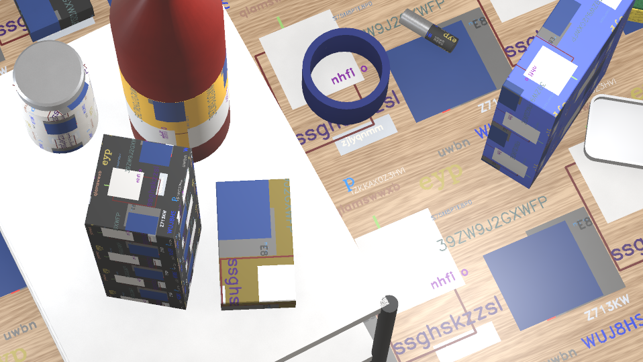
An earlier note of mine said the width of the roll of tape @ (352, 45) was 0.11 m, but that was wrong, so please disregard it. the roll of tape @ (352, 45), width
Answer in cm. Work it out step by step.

Distance: about 212.0 cm
Edge pixels: (302, 76), (388, 76)
Span in pixels = 388 - 302 = 86 px
Focal length: about 2020 px
Actual span = distance * span in pixels / focal length = 212.0 * 86 / 2020 = 9.0 cm
